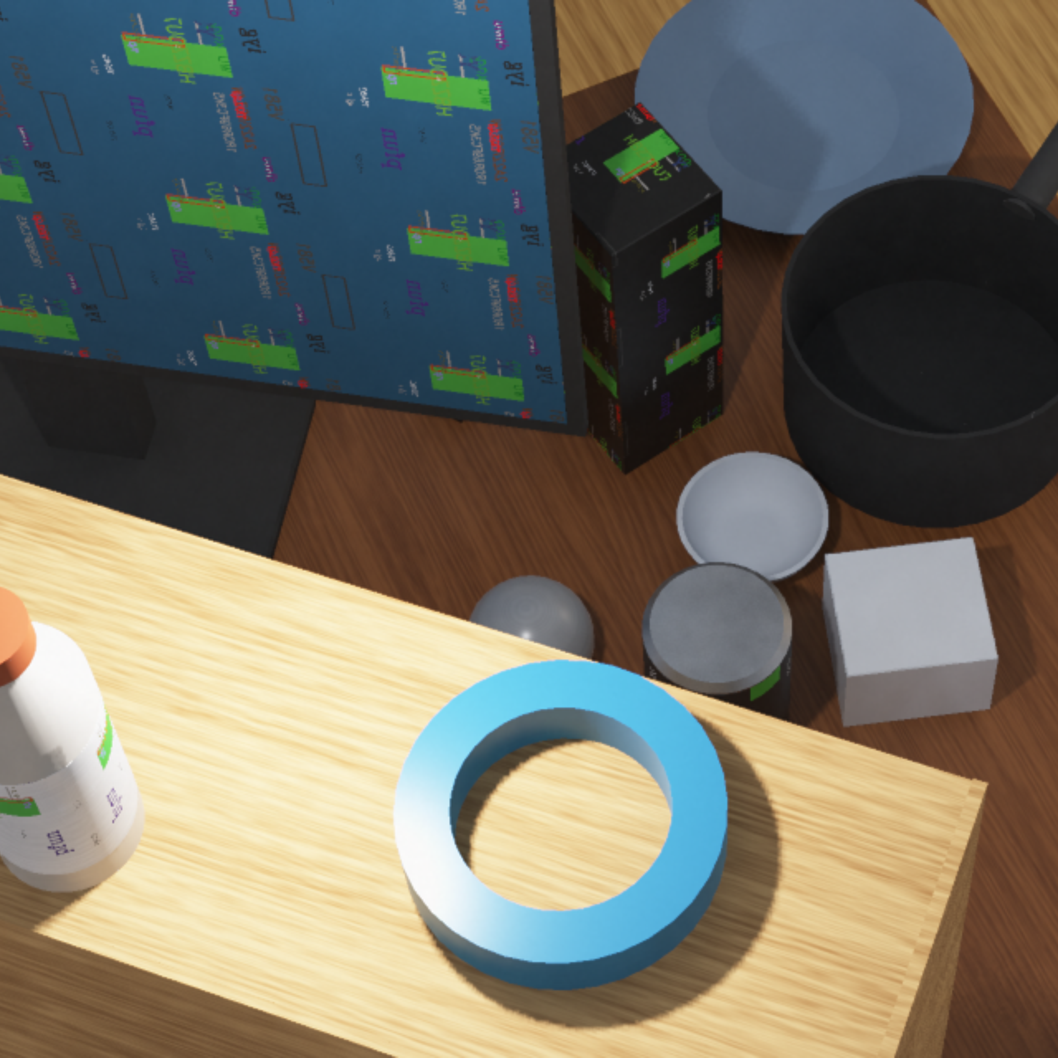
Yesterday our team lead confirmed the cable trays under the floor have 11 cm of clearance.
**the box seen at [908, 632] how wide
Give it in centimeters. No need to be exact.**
8 cm

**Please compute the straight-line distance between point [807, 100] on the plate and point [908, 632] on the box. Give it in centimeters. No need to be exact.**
39 cm

